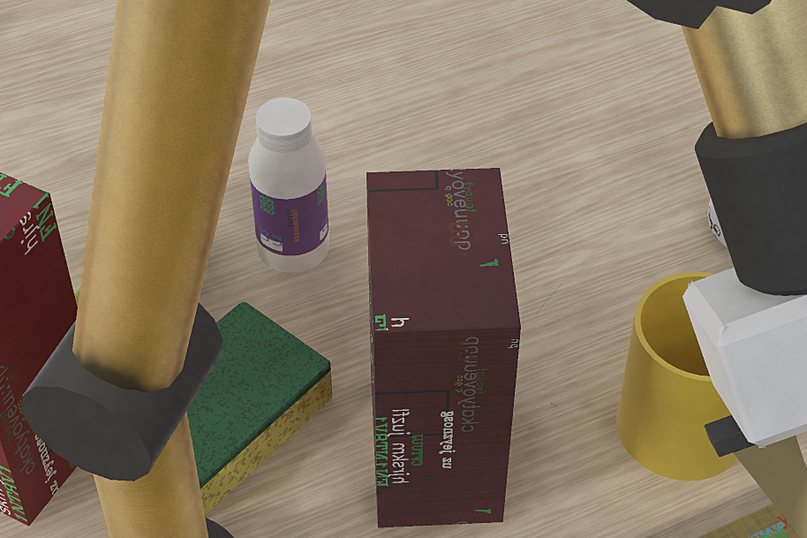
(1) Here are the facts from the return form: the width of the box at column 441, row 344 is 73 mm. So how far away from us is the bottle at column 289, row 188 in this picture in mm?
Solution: 940
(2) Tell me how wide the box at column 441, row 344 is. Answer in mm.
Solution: 73
